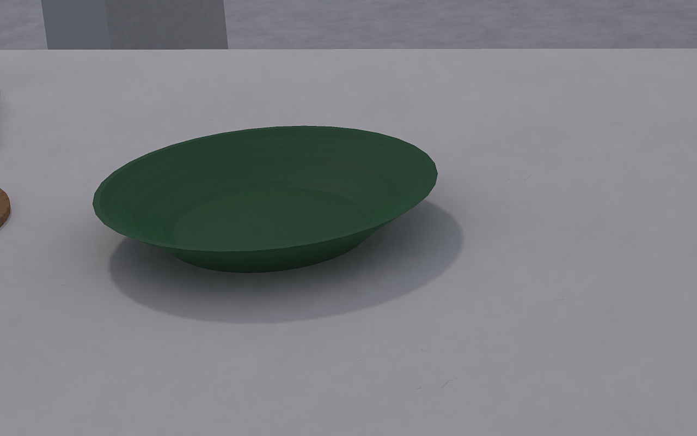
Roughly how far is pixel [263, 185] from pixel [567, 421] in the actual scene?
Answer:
~27.1 centimetres
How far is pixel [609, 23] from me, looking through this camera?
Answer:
That's 417.1 centimetres.
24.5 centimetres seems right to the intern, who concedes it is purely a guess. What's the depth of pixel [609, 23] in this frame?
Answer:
About 417.1 centimetres from the camera.
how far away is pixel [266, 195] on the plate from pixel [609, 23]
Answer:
Straight line: 337 centimetres.
